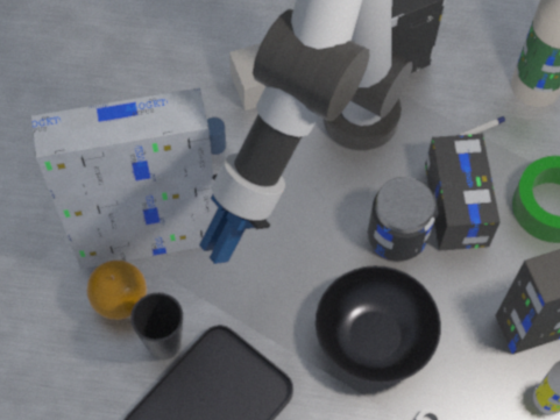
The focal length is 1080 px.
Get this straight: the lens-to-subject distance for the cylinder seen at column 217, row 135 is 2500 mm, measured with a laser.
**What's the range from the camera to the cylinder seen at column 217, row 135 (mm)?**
2500 mm

